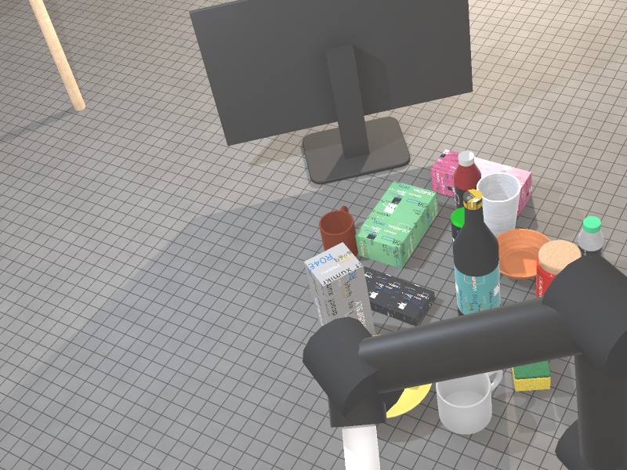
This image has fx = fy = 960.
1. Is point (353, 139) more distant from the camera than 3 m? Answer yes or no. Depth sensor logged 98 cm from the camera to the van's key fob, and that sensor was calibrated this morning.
No.
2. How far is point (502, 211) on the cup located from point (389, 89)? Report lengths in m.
0.39 m.
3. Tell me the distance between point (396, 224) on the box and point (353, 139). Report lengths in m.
0.28 m.
